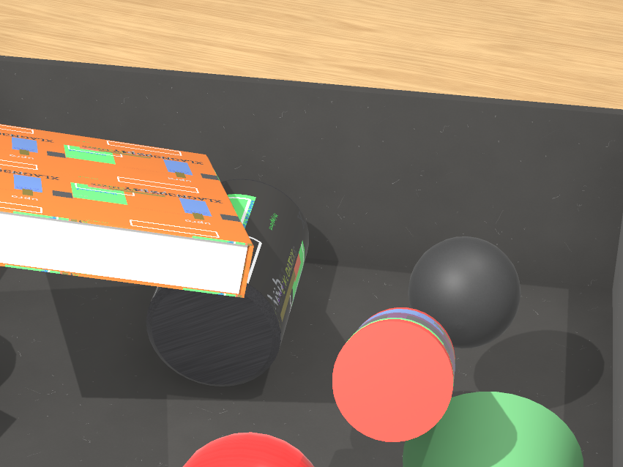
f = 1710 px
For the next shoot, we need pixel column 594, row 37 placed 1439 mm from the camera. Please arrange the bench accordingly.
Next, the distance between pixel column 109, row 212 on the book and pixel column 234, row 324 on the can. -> 127 mm
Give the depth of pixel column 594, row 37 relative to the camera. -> 1351 mm
